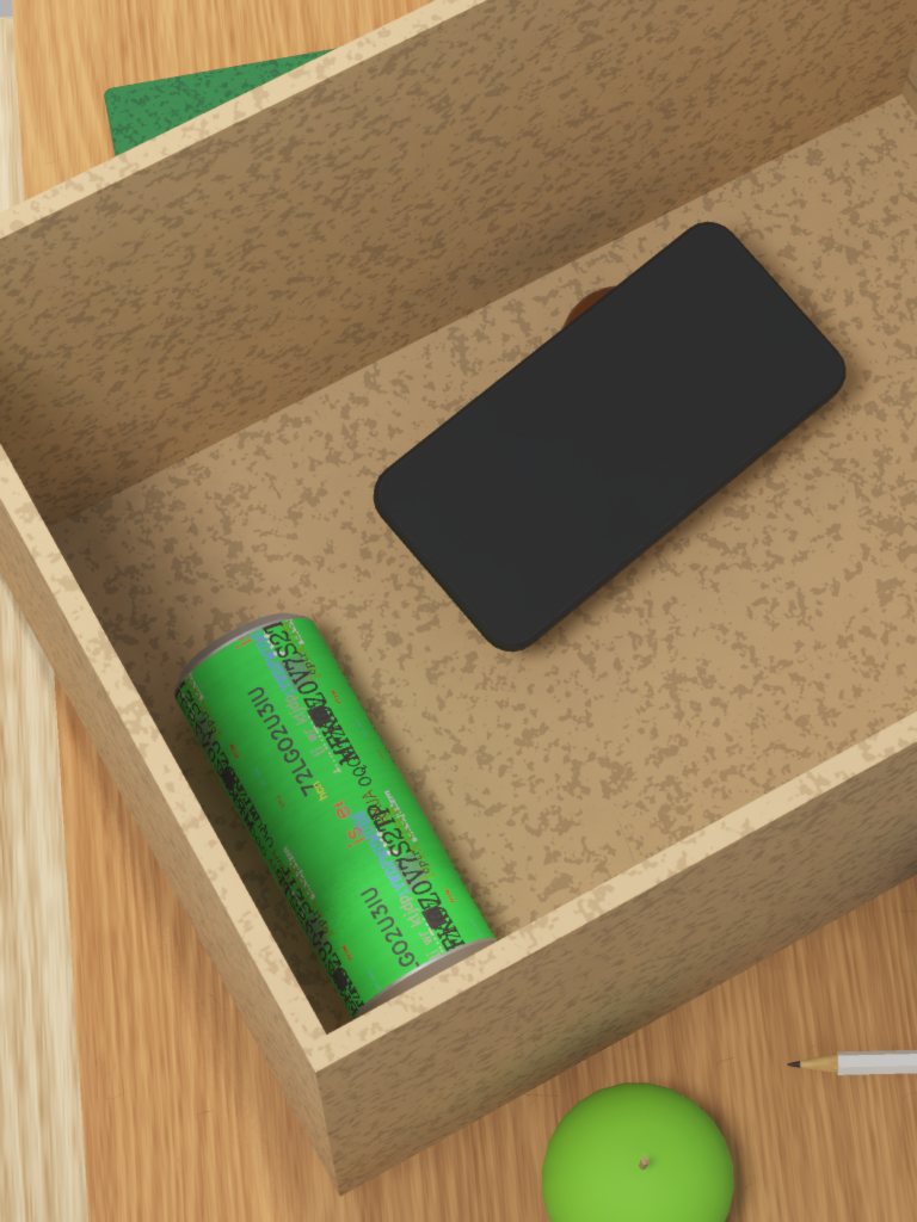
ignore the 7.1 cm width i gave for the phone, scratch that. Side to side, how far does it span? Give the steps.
Distance: about 104.2 cm
Edge pixels: (538, 348), (681, 521)
Span in the image = sqrt((681 - 538)^2 + (521 - 348)^2) = 224 px
Focal length: about 3090 px
True span = distance * span in the image / focal length = 104.2 * 224 / 3090 = 7.6 cm
